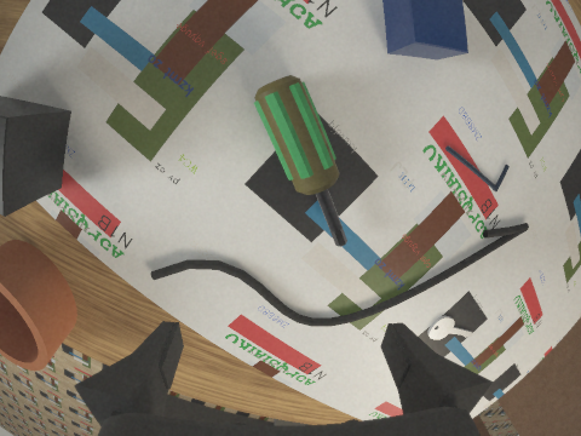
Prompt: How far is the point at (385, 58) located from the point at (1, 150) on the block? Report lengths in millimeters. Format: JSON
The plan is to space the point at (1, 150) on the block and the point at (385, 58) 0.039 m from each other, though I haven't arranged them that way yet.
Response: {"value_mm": 199}

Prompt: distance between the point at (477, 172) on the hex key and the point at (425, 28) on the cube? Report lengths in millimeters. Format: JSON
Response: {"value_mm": 99}

